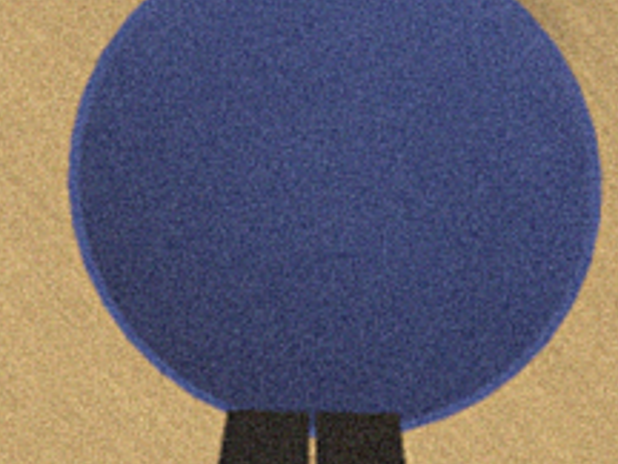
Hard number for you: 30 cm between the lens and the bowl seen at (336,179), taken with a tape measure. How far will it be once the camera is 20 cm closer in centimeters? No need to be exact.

10 cm

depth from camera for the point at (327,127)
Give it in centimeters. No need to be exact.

29 cm

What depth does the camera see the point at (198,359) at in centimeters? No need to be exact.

29 cm

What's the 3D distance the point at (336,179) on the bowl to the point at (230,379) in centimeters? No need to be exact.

6 cm

